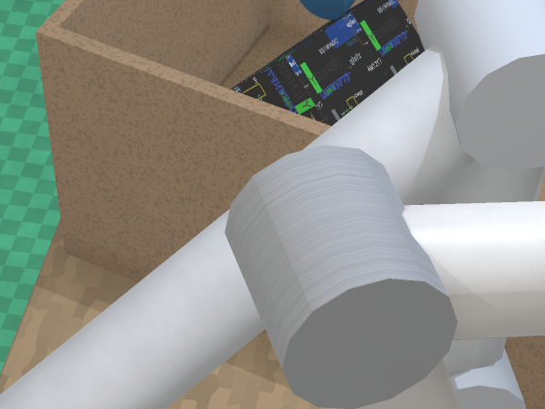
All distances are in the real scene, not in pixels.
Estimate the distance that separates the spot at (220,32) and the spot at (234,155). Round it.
0.3m
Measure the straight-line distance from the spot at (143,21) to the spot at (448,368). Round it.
About 0.4m apart.
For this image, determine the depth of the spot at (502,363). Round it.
It's 1.6m away.
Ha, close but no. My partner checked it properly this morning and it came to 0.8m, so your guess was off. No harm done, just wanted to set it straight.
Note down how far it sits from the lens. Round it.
It's 0.8m.
